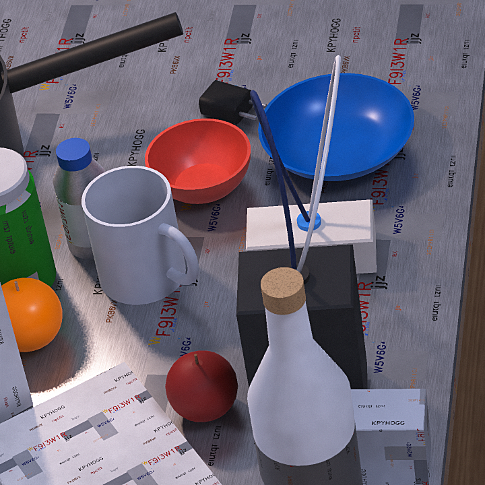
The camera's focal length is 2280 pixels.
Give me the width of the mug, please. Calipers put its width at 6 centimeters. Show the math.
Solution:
Physical size ≈ 6.0 cm (as stated)
Answer: 6.0 cm
